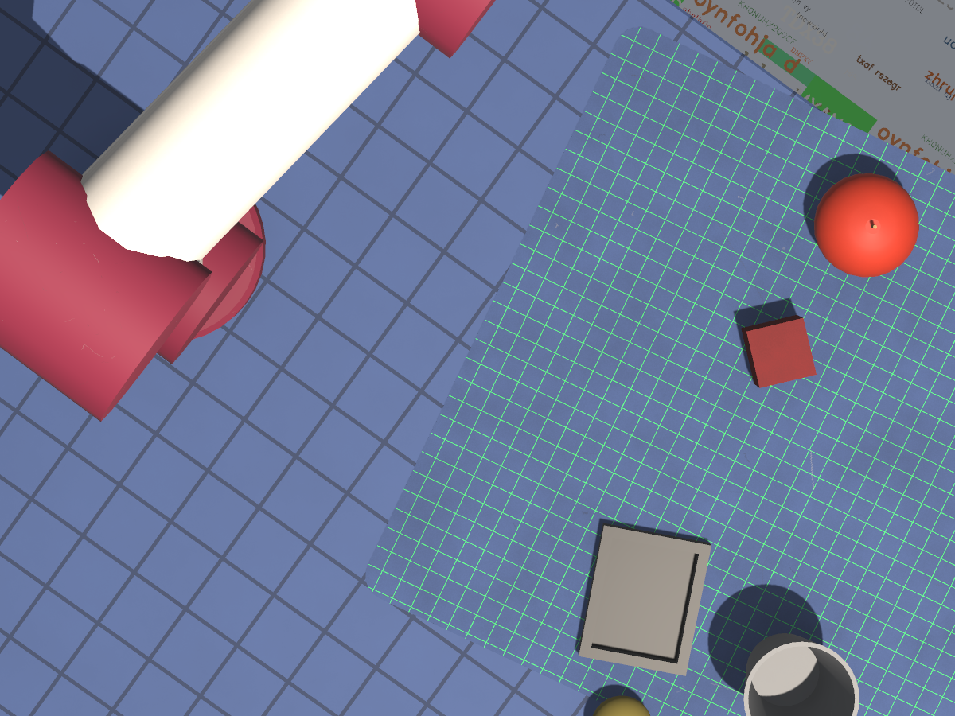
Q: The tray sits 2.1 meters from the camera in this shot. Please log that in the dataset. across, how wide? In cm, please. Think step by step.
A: Depth ≈ 210.0 cm (given)
Opposite edges: (591, 589), (698, 609)
Size in pixels = √((698 - 591)² + (609 - 589)²) = 109 px
Focal length ≈ 3010 px
Actual size = depth × size in pixels / focal length = 210.0 × 109 / 3010 = 7.6 cm
